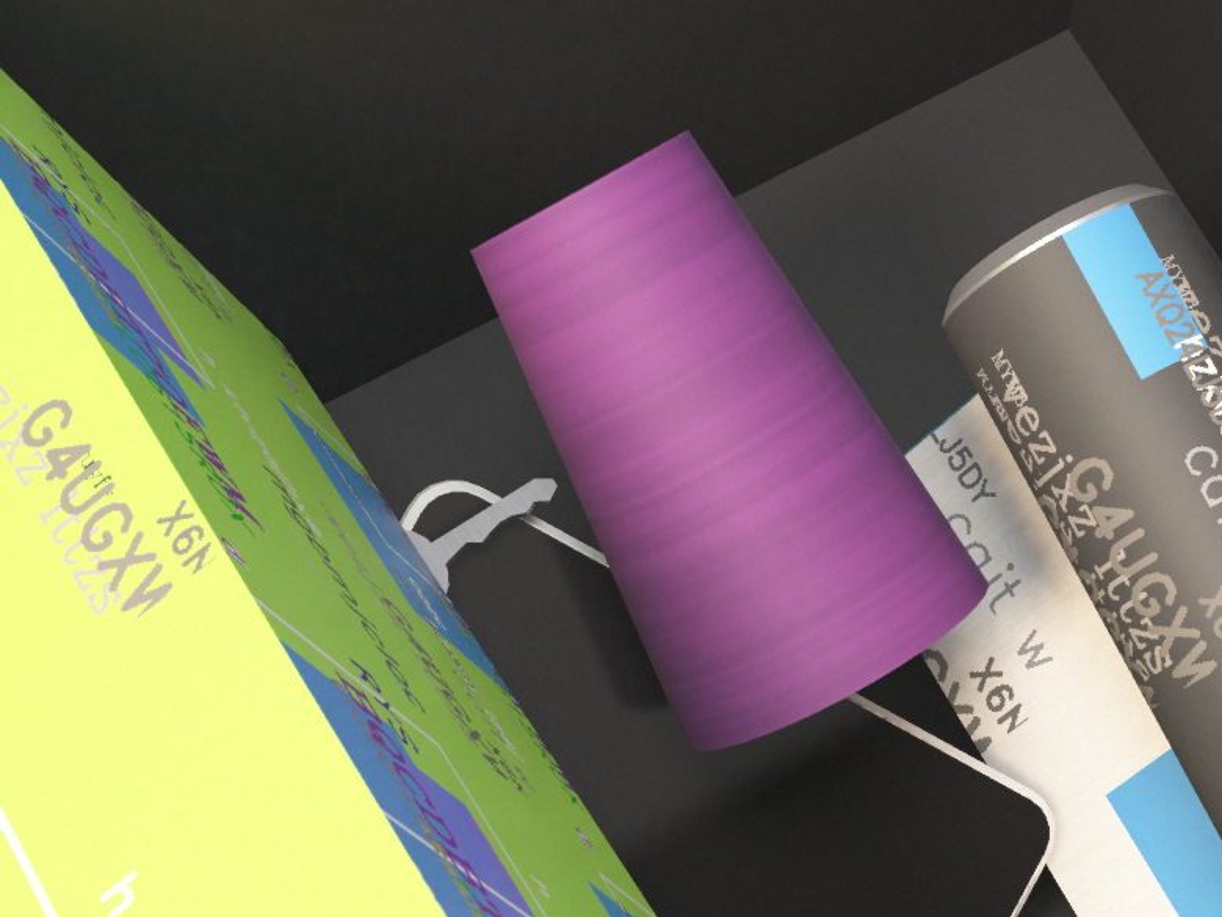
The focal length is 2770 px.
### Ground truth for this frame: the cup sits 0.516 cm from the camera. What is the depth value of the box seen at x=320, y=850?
I'd say 0.358 m.

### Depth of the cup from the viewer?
I think there's been a mix-up: it looks like 0.516 m, not 0.516 cm.

